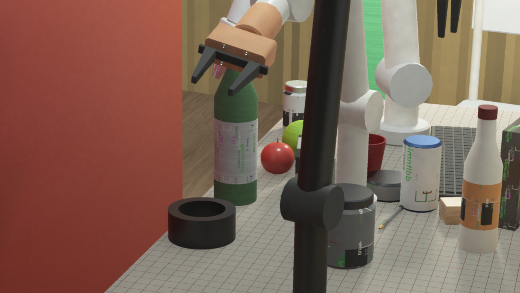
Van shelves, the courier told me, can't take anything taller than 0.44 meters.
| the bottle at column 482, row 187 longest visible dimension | 0.24 meters |
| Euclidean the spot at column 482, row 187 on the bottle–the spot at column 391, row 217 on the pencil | 0.21 meters |
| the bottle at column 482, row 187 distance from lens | 1.77 meters |
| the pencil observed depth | 1.93 meters |
